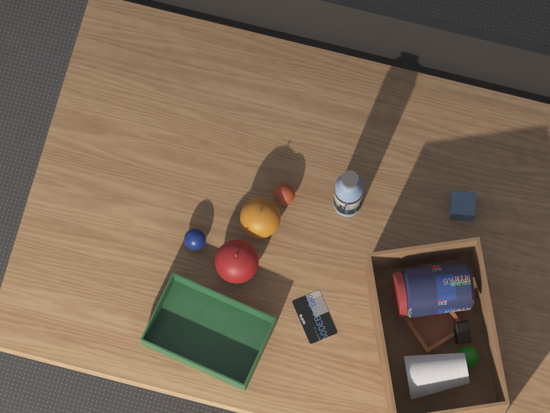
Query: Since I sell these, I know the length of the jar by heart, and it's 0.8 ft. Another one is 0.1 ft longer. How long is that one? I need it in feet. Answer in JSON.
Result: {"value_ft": 0.9}
